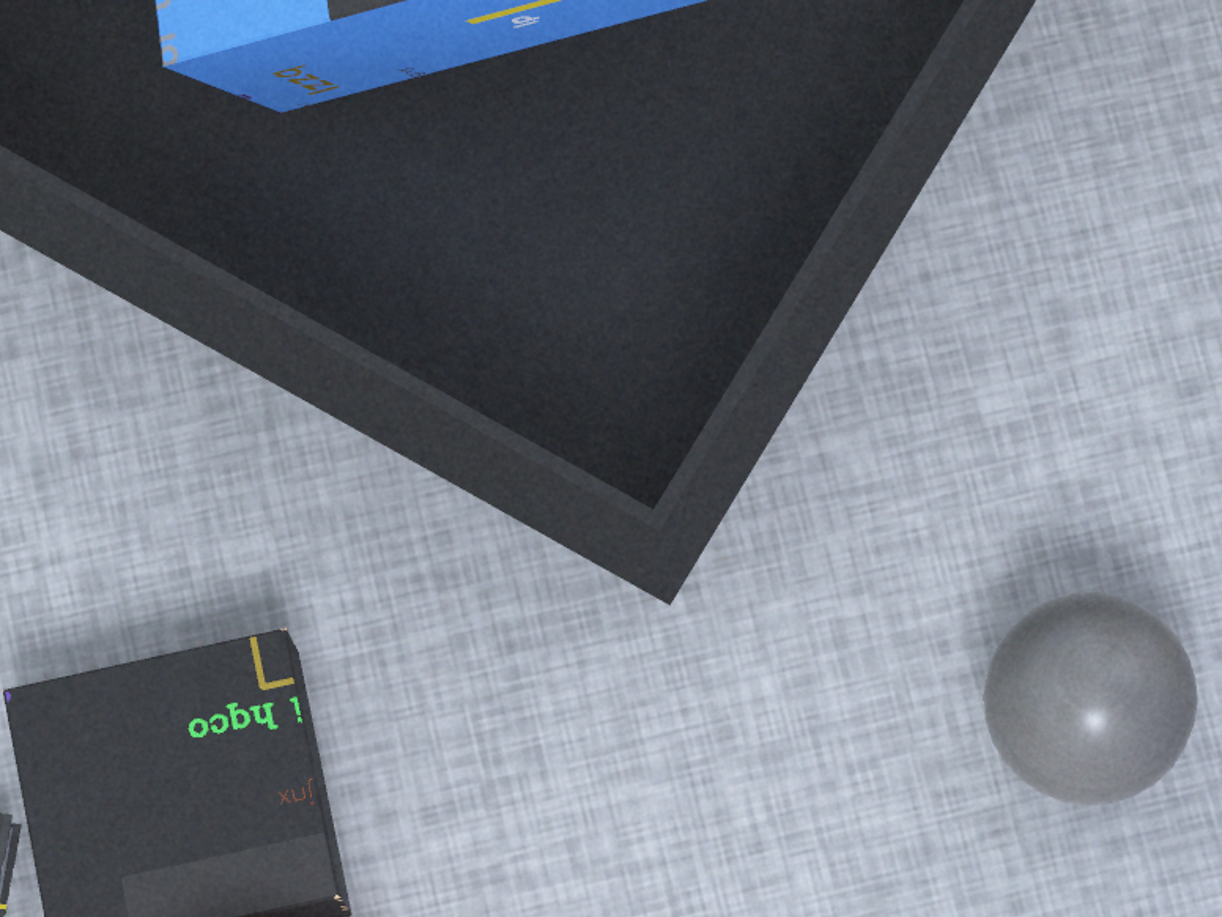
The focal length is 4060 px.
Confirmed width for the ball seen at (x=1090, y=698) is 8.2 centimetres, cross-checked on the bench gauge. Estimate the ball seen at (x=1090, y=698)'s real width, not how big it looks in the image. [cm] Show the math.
True span = 8.2 cm (as stated)
There's nothing to calculate: the width is 8.2 cm.
